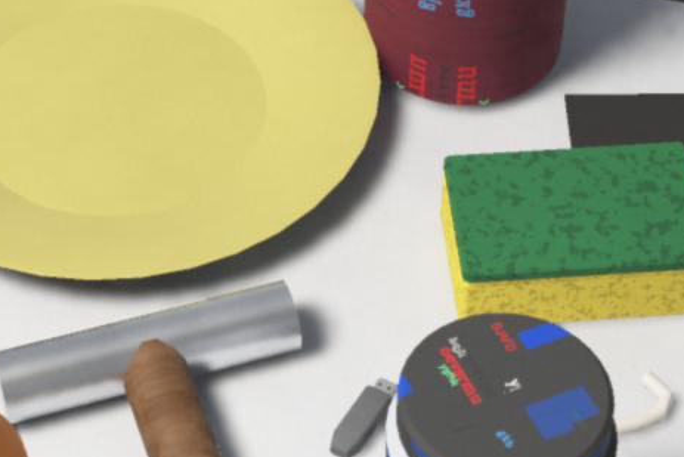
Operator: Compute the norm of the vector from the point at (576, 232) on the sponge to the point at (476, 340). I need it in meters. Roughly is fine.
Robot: 0.16 m
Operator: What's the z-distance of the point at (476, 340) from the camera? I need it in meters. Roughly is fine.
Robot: 0.65 m
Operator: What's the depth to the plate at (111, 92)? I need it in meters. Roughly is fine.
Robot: 0.89 m
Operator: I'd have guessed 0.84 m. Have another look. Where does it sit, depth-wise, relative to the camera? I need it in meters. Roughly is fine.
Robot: 0.89 m
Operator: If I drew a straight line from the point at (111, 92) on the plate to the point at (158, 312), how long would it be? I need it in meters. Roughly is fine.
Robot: 0.14 m
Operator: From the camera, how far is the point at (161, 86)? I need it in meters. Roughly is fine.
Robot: 0.89 m
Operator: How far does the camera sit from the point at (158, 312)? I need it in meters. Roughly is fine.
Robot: 0.79 m
